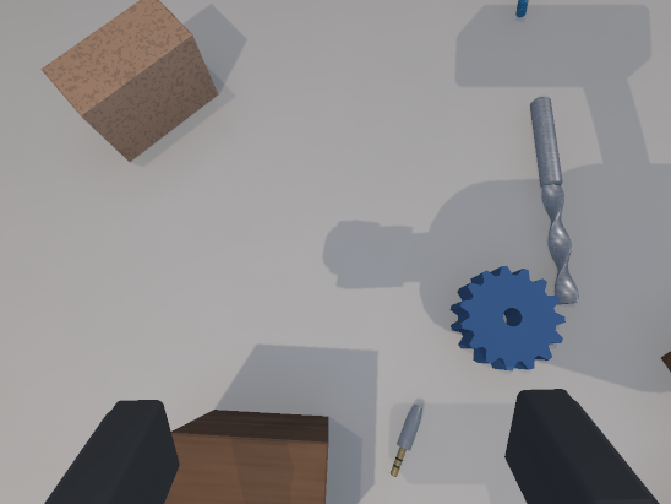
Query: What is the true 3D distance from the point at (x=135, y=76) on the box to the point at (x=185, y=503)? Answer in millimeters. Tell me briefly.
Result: Approximately 186 mm.
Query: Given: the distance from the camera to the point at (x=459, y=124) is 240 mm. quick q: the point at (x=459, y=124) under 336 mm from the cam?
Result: yes
